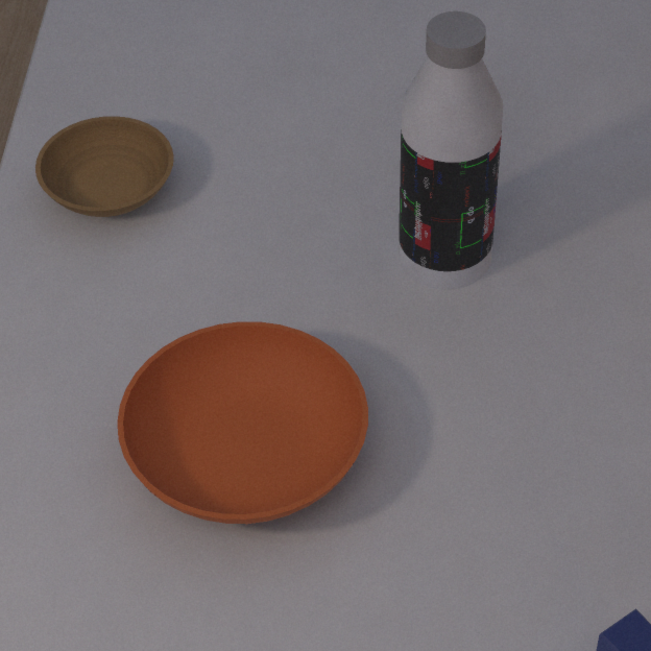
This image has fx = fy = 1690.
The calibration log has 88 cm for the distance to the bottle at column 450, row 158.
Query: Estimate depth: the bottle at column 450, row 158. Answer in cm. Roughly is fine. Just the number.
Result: 88
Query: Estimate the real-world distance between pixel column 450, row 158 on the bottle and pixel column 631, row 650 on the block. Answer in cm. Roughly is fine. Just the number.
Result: 27
